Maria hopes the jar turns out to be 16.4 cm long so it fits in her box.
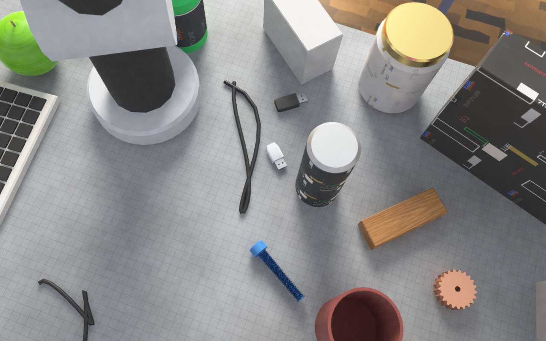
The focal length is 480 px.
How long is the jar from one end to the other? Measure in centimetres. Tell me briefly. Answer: I'd say 13.8 cm.
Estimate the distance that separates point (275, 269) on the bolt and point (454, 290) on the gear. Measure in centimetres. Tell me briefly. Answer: It comes to 20.1 cm.
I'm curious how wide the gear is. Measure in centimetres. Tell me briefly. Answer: That'd be about 4.6 cm.
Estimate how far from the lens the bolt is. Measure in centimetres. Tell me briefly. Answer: Roughly 53.4 cm.
